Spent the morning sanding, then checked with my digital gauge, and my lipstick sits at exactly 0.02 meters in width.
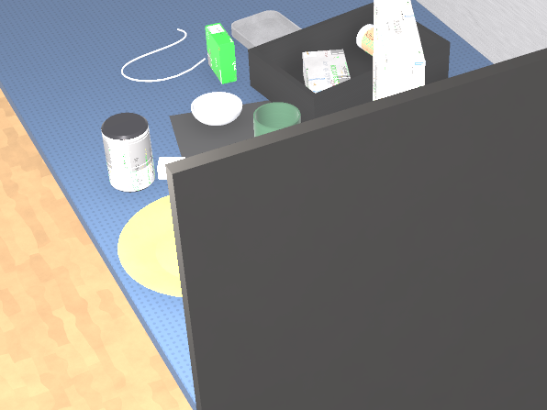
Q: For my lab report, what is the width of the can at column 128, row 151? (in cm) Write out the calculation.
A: Depth ≈ 188.1 cm
Endpoints: (105, 156), (150, 148)
Apparent size = √((150 - 105)² + (156 - 148)²) = 46 px
Focal length ≈ 1190 px
Physical size = depth × apparent size / focal length = 188.1 × 46 / 1190 = 7.3 cm
